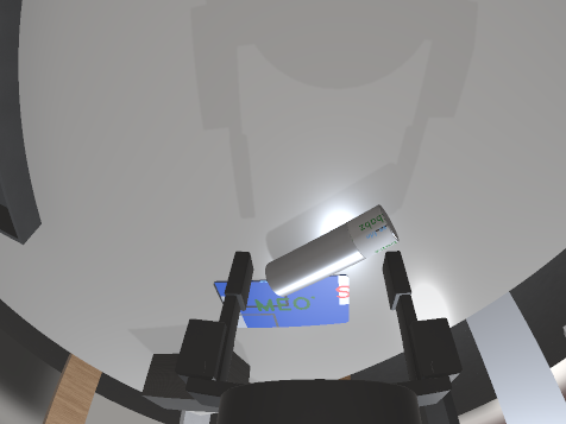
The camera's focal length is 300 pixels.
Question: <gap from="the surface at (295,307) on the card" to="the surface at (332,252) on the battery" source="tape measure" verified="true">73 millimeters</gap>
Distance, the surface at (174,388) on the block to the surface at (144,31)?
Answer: 265 millimeters

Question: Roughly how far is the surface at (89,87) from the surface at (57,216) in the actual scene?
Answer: 101 millimeters

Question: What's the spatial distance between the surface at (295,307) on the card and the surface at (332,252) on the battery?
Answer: 73 millimeters

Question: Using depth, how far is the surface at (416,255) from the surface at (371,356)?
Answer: 130 millimeters

